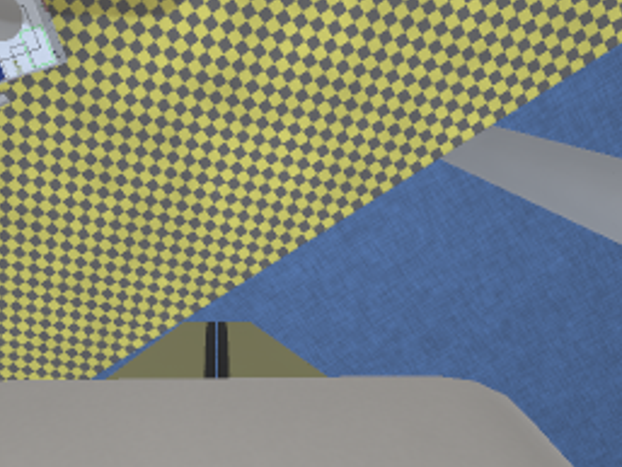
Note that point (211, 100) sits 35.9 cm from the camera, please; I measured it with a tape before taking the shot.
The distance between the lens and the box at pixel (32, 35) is 29.7 cm.
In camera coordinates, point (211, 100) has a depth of 35.9 cm.
